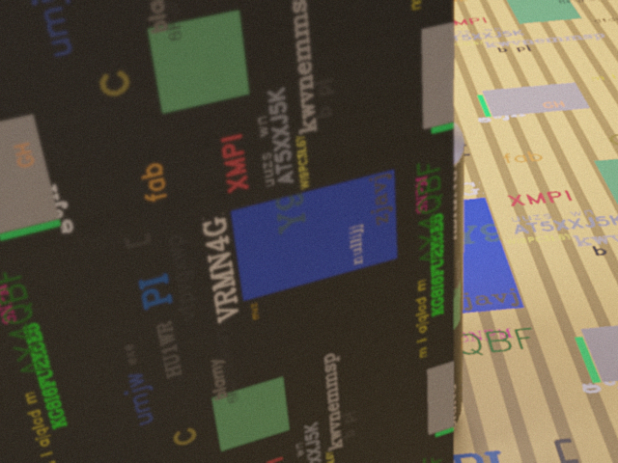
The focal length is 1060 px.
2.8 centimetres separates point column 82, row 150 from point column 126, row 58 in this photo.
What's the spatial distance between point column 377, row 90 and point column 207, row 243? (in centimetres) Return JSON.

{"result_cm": 6.6}

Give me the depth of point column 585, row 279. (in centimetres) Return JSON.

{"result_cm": 62}

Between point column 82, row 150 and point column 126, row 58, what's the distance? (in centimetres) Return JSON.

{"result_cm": 2.8}

